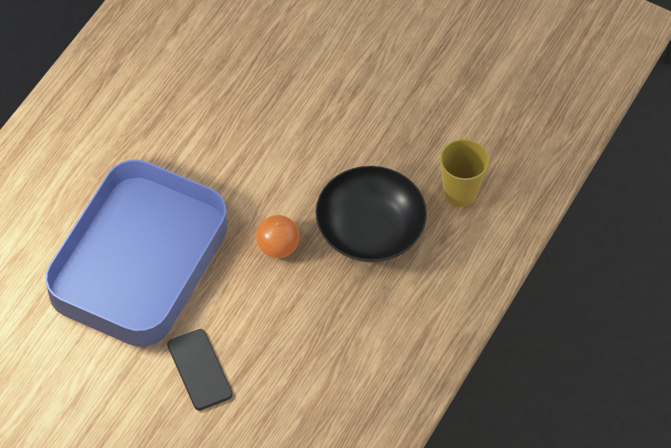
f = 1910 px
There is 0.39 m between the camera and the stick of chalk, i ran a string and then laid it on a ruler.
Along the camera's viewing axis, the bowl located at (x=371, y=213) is 3.46 m out.
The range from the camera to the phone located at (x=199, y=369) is 3.29 m.
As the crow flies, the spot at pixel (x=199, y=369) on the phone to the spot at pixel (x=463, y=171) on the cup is 0.61 m.
